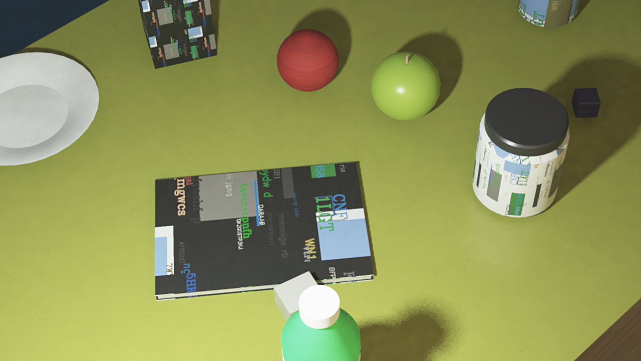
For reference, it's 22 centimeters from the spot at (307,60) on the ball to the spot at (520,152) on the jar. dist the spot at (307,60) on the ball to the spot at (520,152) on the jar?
22 centimeters
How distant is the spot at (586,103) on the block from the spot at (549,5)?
approx. 11.6 centimeters
